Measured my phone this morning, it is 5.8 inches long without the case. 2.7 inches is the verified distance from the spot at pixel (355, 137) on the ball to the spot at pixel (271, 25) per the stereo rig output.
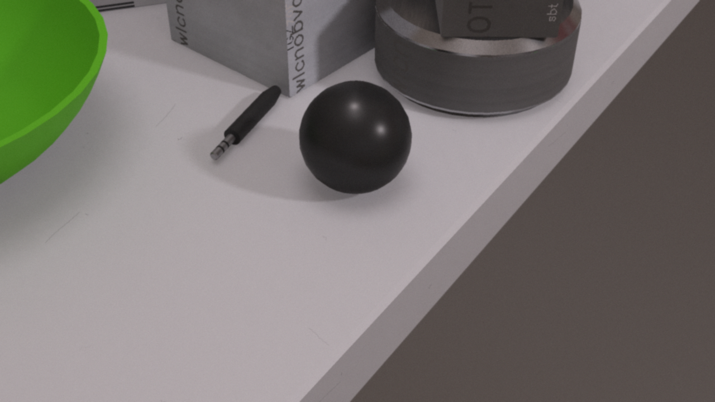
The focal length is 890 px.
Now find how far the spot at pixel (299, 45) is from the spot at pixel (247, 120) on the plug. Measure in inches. 1.3
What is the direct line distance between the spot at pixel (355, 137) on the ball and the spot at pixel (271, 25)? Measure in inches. 2.7
